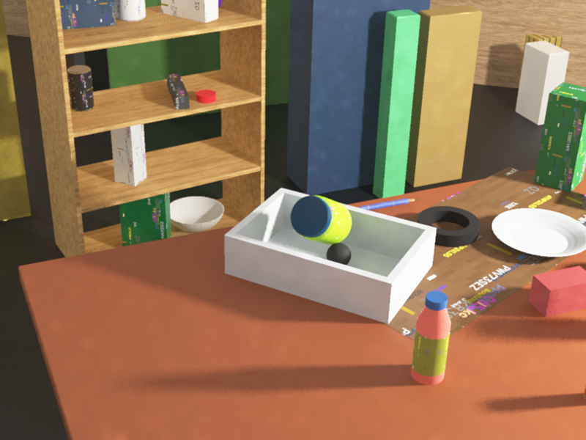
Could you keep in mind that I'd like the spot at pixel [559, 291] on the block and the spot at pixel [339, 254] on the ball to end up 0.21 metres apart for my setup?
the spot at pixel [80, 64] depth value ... 4.03 metres
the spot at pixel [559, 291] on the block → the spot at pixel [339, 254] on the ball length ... 0.36 metres
